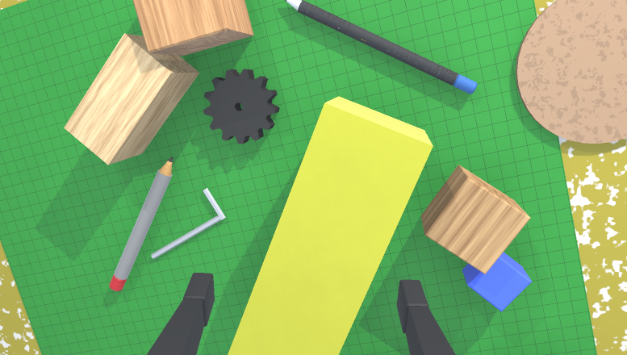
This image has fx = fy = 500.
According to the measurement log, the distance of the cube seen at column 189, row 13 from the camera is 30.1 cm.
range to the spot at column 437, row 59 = 33.8 cm
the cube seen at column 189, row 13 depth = 30.1 cm
